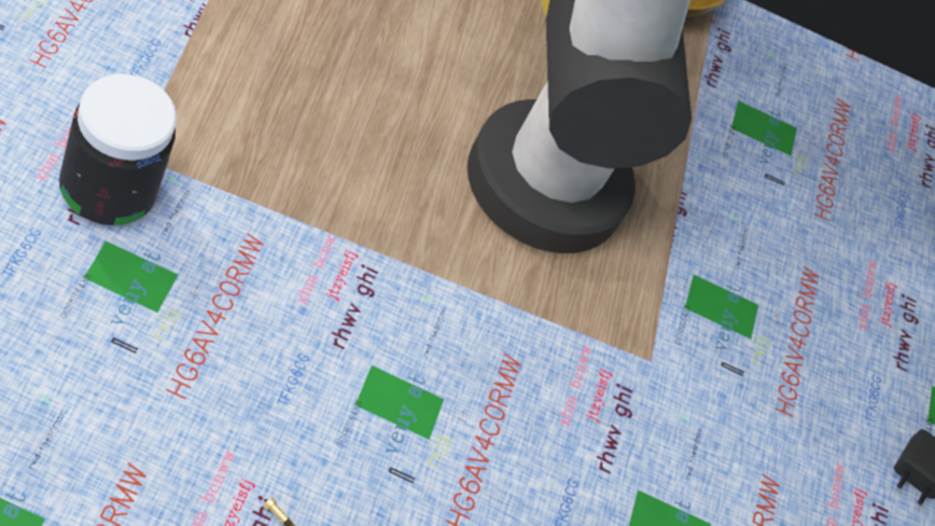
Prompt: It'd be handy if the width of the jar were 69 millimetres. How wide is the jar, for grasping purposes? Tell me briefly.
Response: Maybe 71 millimetres.

